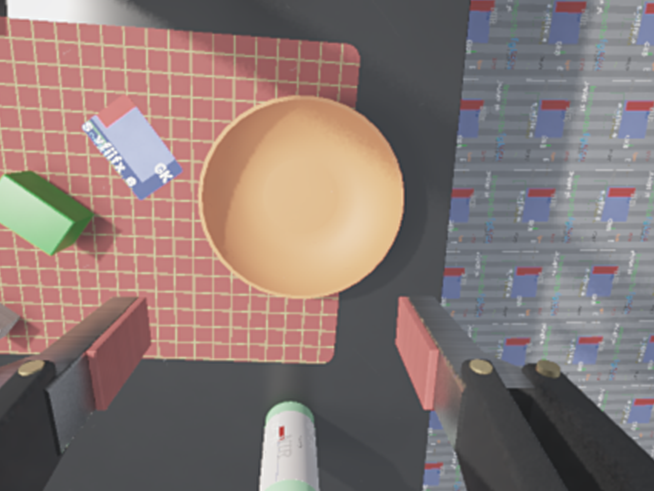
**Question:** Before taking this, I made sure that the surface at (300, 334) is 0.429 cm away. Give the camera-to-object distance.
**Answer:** 0.429 cm can't be right. It looks like about 0.429 meters.

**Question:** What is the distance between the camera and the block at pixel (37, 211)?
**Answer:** About 0.33 meters.

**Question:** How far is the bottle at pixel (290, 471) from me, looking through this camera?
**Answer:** About 0.363 meters.

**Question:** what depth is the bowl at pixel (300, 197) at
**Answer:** About 0.382 meters.

